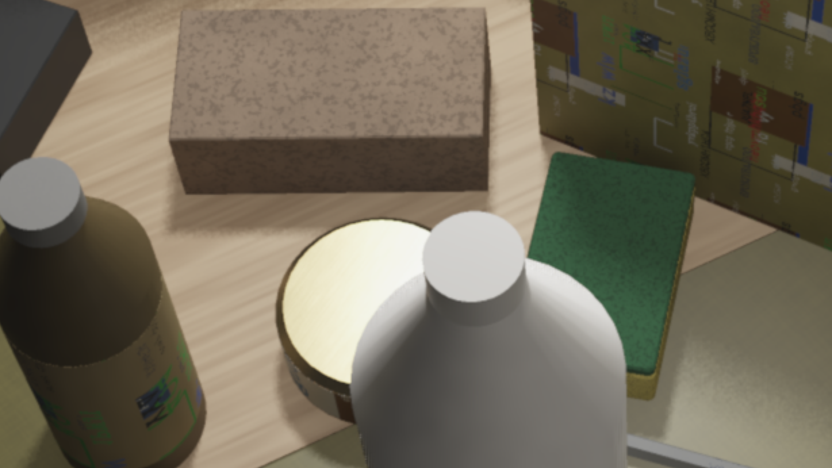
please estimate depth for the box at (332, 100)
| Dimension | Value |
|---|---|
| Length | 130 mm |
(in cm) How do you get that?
Actual size: about 13.0 cm (your figure)
Opposite edges: (172, 102), (489, 99)
Size in pixels = sqrt((489 - 172)^2 + (102 - 99)^2) = 317 px
Focal length: about 2490 px
Distance from the camera = focal length * actual size / size in pixels = 2490 * 13.0 / 317 = 102.1 cm
